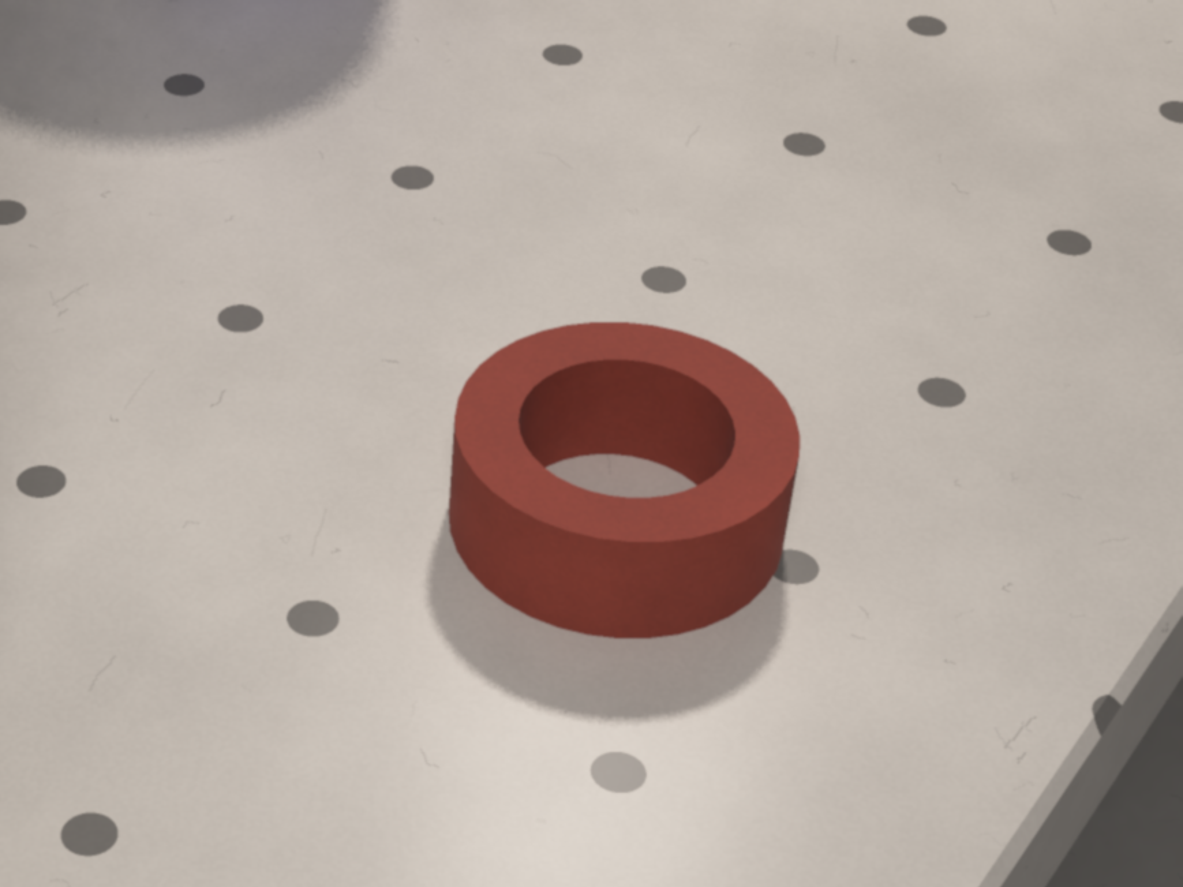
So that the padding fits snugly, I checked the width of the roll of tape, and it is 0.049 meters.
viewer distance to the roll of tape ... 0.365 meters
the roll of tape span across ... 0.049 meters
